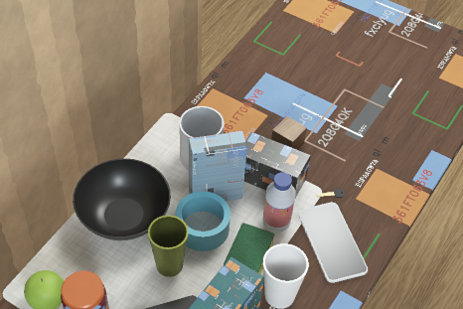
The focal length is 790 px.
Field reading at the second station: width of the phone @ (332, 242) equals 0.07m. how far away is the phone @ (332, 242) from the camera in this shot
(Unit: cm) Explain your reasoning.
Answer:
True size = 7.0 cm (given)
Endpoints: (314, 250), (350, 234)
Size in pixels = √((350 − 314)² + (250 − 234)²) = 39 px
Distance = focal length × true size / size in pixels = 790 × 7.0 / 39 = 141.8 cm
